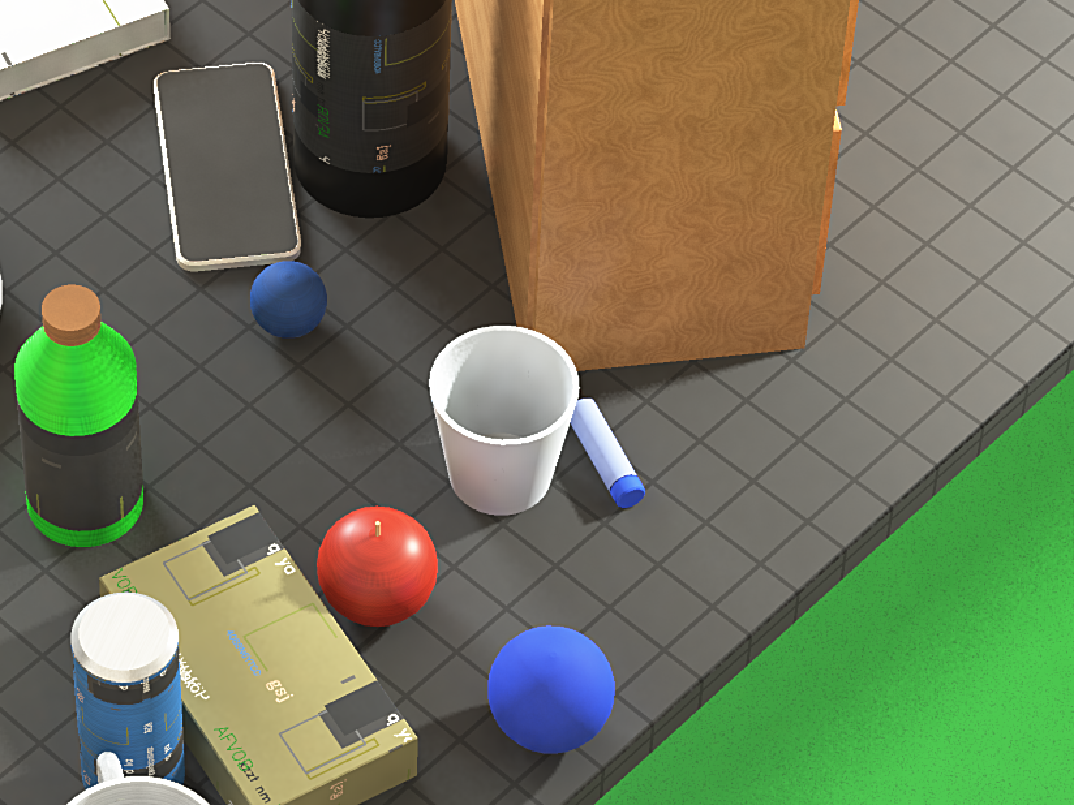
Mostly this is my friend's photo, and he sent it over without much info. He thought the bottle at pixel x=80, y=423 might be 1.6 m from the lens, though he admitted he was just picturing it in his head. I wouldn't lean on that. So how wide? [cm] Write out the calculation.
Depth: about 236.3 cm
Endpoints: (19, 420), (139, 411)
Span in the image = sqrt((139 - 19)^2 + (420 - 411)^2) = 120 px
Focal length: about 4540 px
Physical span = depth * span in the image / focal length = 236.3 * 120 / 4540 = 6.2 cm
